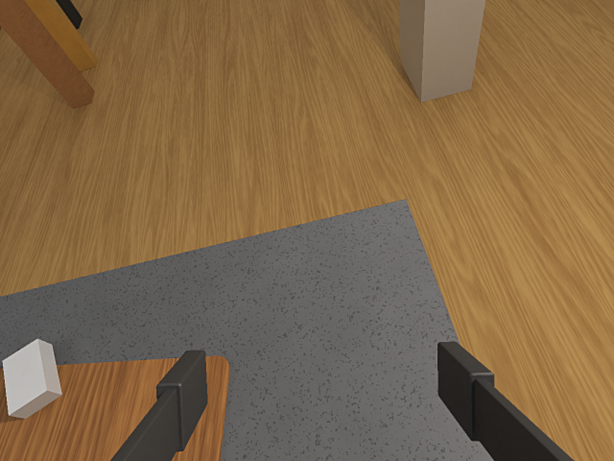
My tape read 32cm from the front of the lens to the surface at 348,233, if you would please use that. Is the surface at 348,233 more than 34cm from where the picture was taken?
no
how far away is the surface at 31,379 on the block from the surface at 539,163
approximately 106.1cm
